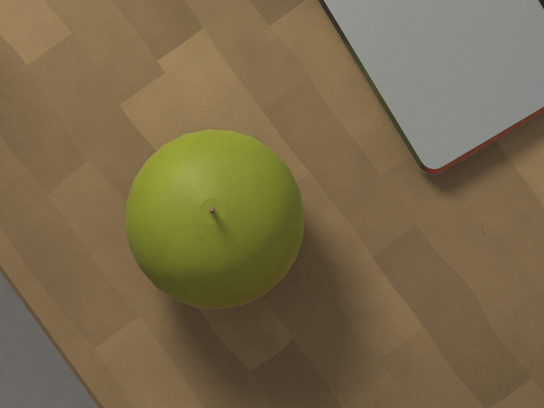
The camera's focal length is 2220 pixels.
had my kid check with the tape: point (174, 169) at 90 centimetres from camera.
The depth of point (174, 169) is 90 centimetres.
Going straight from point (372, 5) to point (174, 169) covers 12 centimetres.
